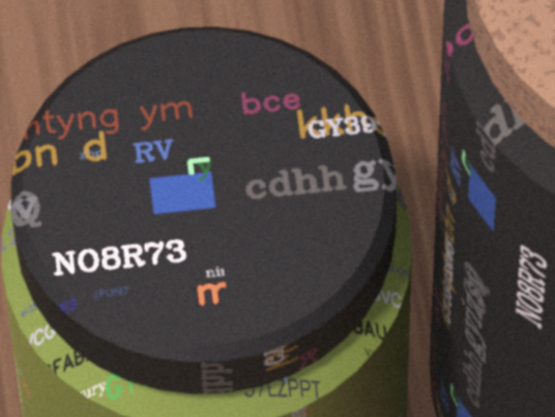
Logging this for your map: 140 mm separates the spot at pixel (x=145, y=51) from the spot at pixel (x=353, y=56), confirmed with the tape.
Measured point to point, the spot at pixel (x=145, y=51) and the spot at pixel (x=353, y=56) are 140 mm apart.
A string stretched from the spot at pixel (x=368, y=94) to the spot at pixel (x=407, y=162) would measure 19 mm.
